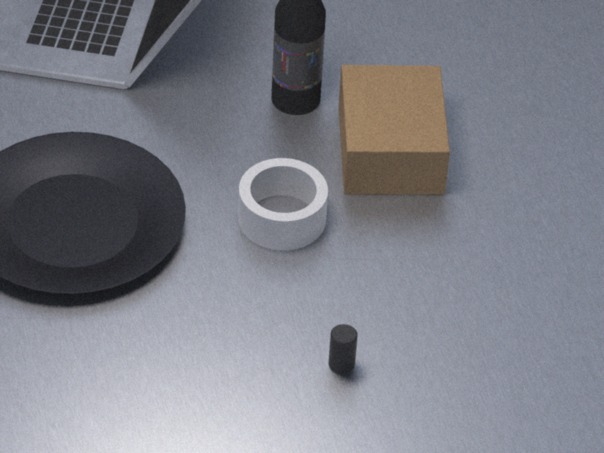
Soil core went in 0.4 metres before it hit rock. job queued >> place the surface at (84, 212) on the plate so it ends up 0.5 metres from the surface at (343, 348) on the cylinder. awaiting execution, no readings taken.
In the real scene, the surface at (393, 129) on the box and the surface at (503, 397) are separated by 0.4 metres, point to point.
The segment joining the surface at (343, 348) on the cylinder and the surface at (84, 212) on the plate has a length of 0.4 metres.
